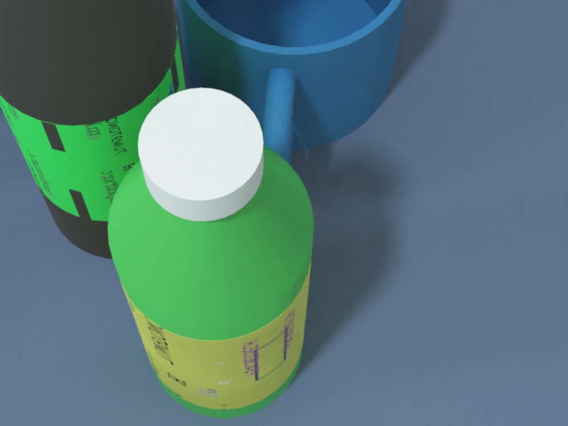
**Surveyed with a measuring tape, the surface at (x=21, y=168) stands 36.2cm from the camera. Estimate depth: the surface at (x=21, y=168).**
36.2cm

